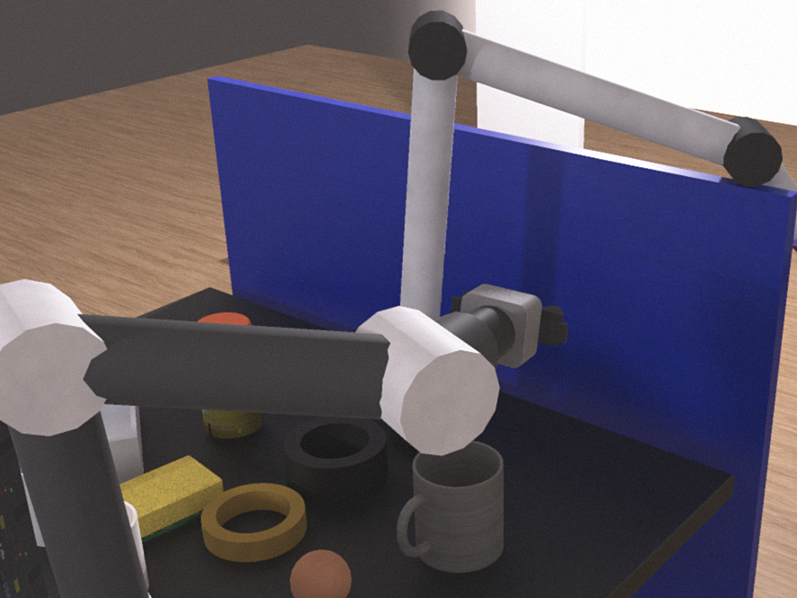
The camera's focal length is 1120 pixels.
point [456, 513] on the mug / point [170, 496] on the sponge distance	315 mm.
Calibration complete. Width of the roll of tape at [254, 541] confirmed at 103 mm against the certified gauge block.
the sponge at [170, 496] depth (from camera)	1168 mm.
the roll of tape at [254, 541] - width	103 mm.
